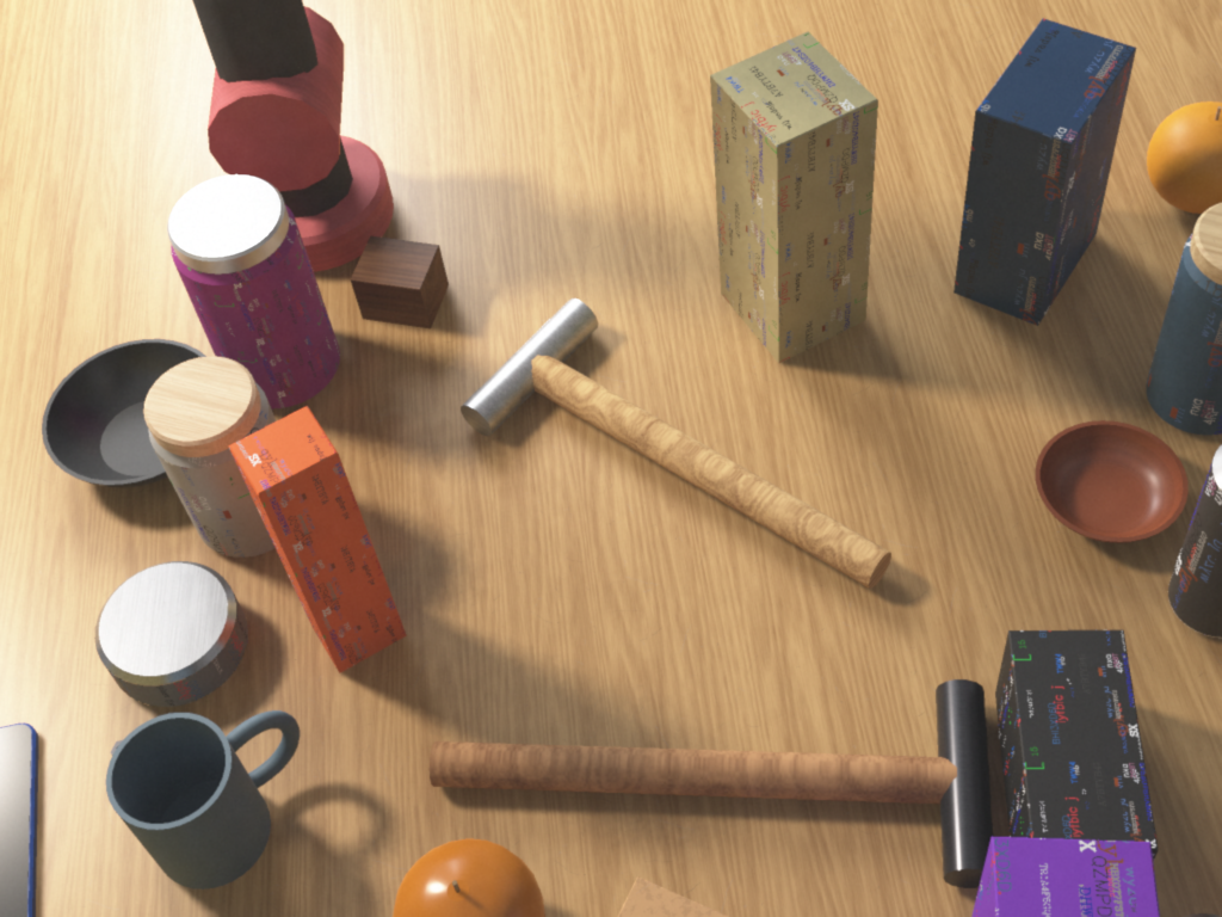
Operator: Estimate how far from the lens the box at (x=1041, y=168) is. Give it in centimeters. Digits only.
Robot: 98.5
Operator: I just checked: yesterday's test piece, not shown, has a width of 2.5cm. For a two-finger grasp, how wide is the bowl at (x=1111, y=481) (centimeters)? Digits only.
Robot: 8.9
